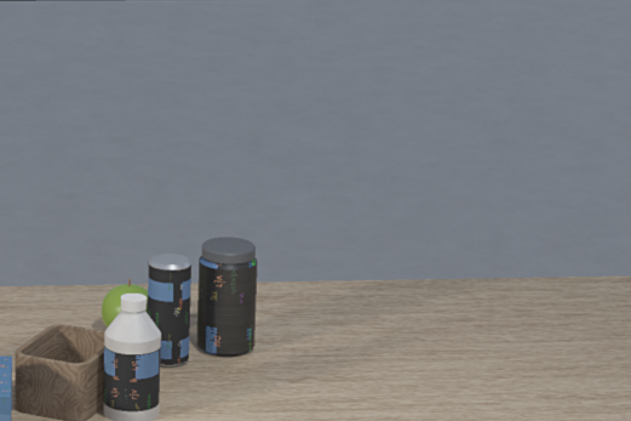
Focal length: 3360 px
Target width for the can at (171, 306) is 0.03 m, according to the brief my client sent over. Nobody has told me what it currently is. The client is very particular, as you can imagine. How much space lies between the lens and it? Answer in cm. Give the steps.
True span ~ 5.1 cm
Edge pixels: (148, 310), (189, 310)
Apparent span = 189 - 148 = 41 px
Depth = focal length * true span / apparent span = 3360 * 5.1 / 41 = 418.0 cm
